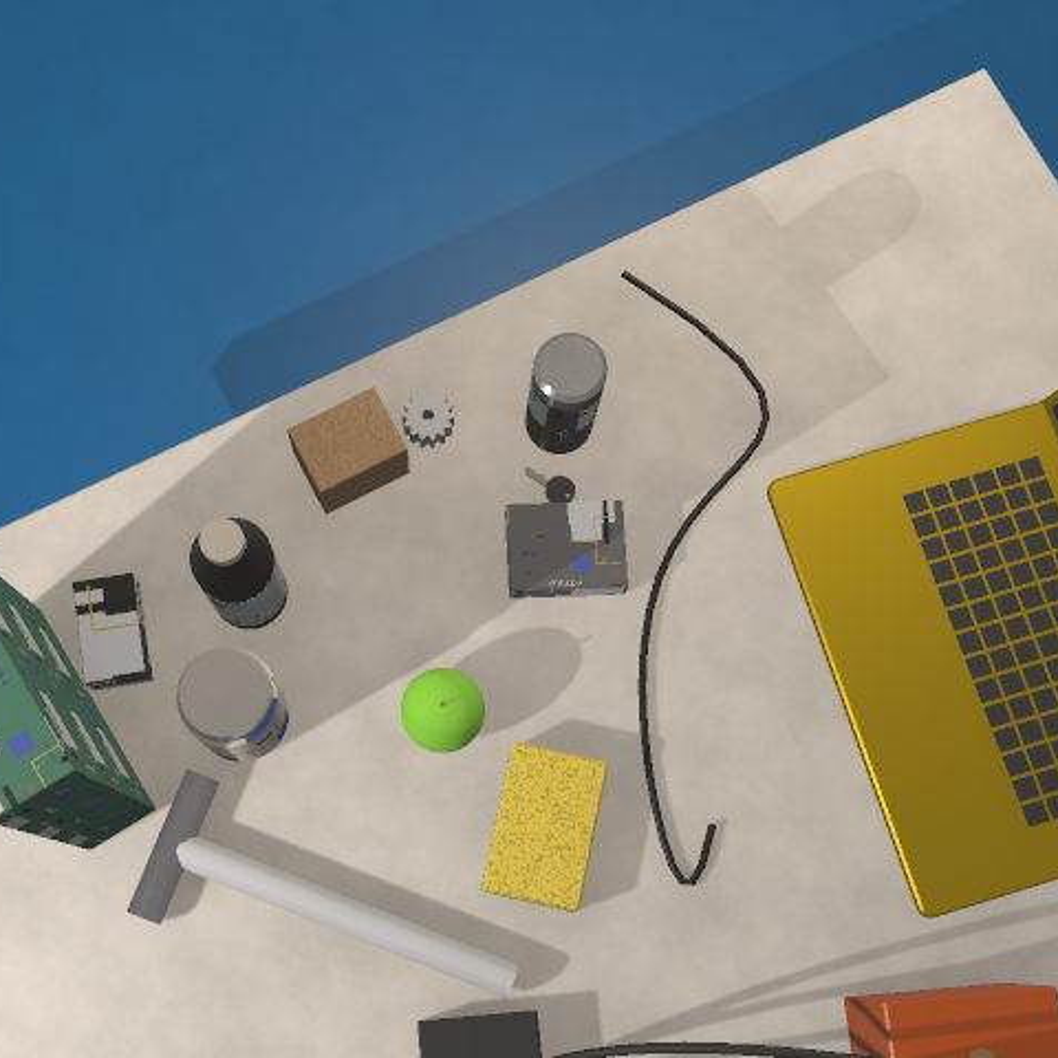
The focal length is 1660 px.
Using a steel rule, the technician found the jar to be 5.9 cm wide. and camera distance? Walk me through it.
Actual size = 5.9 cm (given)
Edges: (198, 737), (267, 669)
Size in pixels = √((267 - 198)² + (737 - 669)²) = 97 px
Distance = focal length × actual size / size in pixels = 1660 × 5.9 / 97 = 101.0 cm
